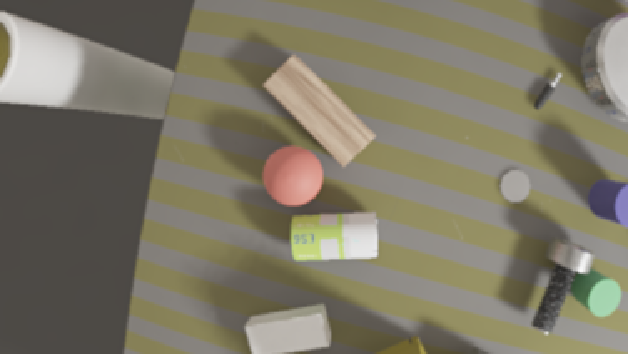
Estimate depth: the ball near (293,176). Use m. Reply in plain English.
The ball near (293,176) is at a depth of 0.308 m.
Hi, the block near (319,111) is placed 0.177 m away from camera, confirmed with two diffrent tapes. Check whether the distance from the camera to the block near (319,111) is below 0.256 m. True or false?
True.
